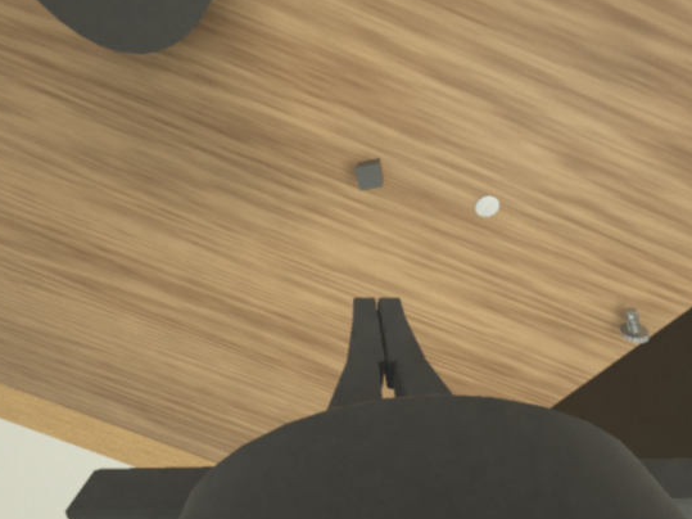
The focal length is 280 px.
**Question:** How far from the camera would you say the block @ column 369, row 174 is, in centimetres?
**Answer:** about 21.1 cm

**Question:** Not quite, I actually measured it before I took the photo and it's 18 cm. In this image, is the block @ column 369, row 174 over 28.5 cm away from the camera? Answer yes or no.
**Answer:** no

